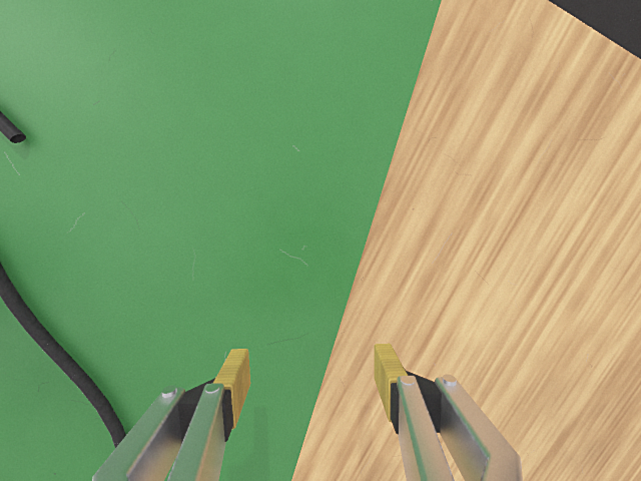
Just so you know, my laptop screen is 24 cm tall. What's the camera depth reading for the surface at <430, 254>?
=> about 16.9 cm
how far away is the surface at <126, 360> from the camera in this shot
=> about 17 cm
